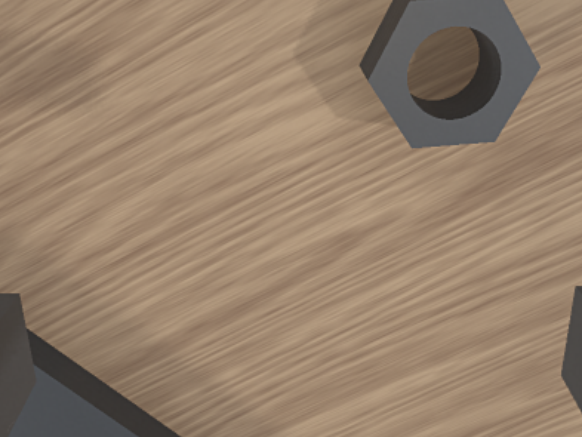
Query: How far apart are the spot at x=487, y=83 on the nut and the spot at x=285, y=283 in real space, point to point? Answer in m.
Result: From the spot at x=487, y=83 on the nut to the spot at x=285, y=283 it is 0.088 m.
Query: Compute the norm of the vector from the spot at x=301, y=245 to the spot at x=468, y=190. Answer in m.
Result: The direct distance between the spot at x=301, y=245 and the spot at x=468, y=190 works out to 0.054 m.
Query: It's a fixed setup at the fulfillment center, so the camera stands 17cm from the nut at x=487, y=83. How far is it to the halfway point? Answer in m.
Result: That comes to 0.085 m.
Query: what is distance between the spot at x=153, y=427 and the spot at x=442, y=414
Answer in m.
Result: The spot at x=153, y=427 and the spot at x=442, y=414 are 0.094 m apart.
